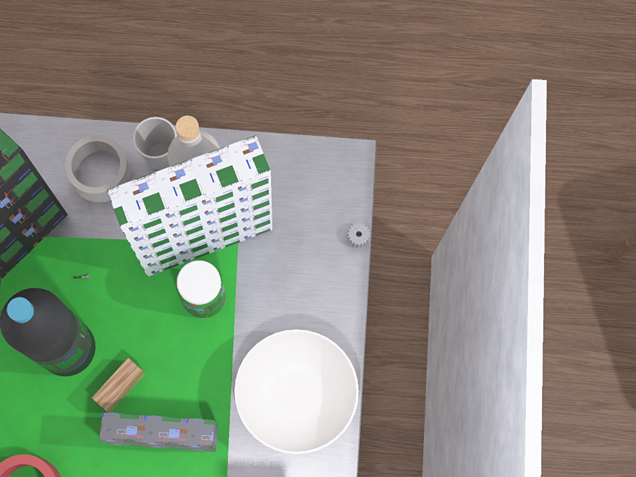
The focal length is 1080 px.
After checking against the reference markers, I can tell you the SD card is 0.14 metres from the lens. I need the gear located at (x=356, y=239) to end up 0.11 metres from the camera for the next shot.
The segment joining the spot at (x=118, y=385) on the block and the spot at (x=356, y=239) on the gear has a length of 0.43 metres.
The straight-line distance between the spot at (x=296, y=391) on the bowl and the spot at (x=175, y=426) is 0.2 metres.
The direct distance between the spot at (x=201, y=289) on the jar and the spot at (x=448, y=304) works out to 0.74 metres.
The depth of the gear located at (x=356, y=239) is 1.68 metres.
